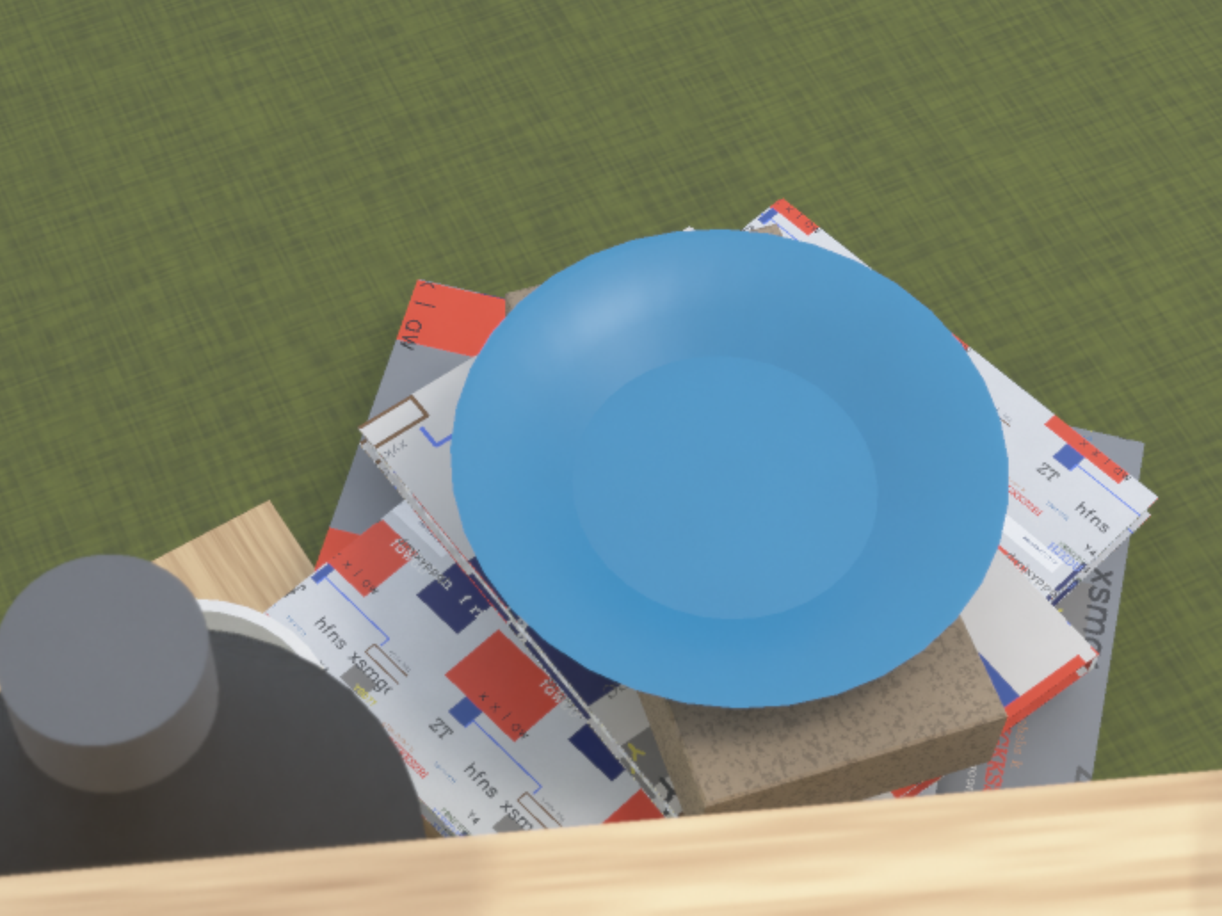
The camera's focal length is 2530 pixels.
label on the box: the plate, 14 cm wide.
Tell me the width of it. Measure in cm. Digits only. 14
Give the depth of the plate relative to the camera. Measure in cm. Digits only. 65.5
